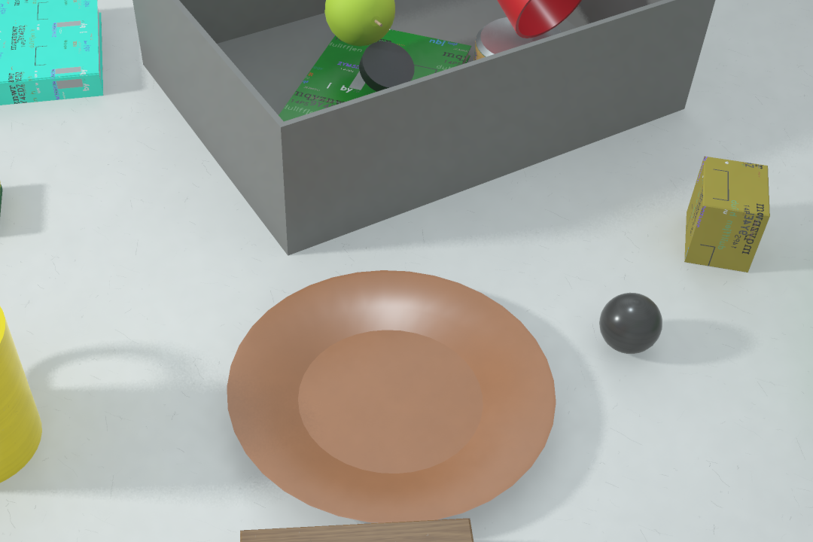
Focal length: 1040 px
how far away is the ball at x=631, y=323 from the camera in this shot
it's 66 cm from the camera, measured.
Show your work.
Depth: about 66.0 cm (given)
Answer: 66.0 cm
